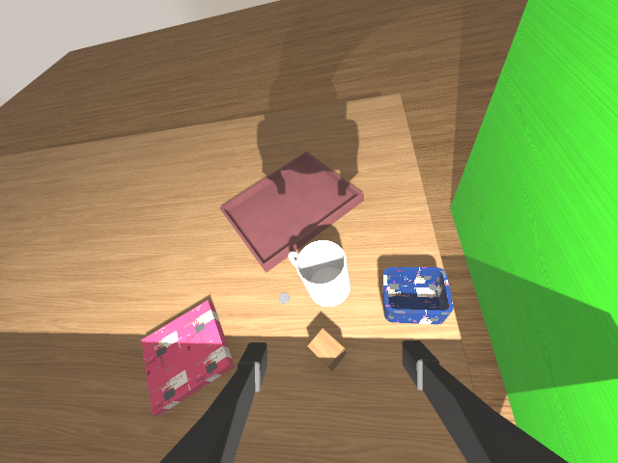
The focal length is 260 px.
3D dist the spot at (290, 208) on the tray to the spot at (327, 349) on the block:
13.5 in
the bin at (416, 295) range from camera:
18.4 in
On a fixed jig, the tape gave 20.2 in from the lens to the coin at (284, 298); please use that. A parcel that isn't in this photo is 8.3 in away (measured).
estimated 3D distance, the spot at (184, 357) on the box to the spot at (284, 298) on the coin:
7.8 in
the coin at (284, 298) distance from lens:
20.2 in
